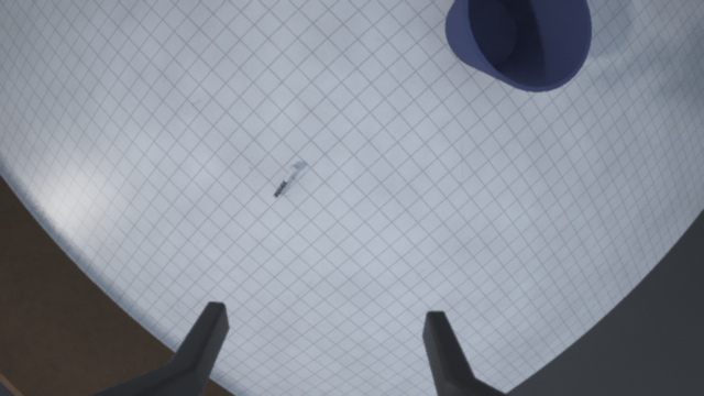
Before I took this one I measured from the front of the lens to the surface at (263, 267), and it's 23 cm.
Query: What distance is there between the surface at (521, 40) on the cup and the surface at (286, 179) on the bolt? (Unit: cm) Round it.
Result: 16 cm
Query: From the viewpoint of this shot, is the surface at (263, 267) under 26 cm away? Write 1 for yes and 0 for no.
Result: 1
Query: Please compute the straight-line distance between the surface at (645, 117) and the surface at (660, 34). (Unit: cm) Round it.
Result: 7 cm
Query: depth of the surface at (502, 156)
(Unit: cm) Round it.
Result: 21 cm
